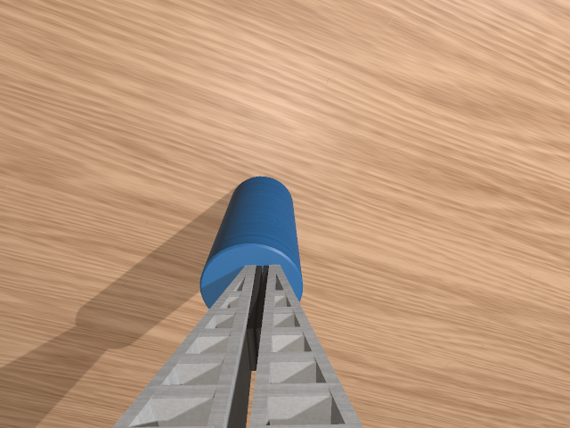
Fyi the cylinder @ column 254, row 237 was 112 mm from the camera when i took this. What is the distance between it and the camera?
112 mm.

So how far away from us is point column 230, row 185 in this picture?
Approximately 184 mm.

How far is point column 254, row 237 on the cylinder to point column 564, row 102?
Approximately 186 mm.

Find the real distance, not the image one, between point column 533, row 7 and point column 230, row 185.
Approximately 177 mm.

